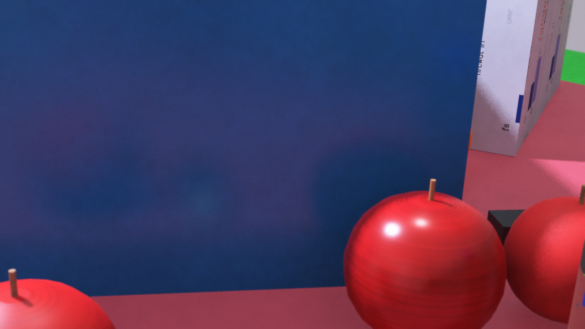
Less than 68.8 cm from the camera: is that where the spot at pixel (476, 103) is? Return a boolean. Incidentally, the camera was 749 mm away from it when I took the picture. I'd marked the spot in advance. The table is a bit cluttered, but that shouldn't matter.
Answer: False
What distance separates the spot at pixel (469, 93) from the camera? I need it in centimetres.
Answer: 47 cm
